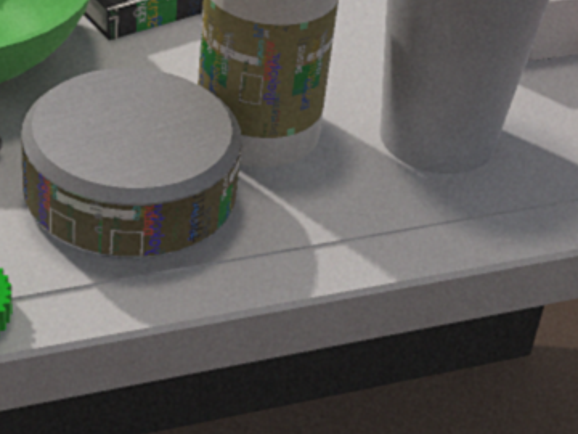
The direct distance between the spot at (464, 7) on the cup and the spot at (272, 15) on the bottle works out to 2.9 inches.
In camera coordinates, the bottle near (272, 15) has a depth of 21.6 inches.
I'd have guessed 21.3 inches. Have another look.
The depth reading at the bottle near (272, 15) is 21.6 inches.
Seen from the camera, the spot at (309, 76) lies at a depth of 22.6 inches.
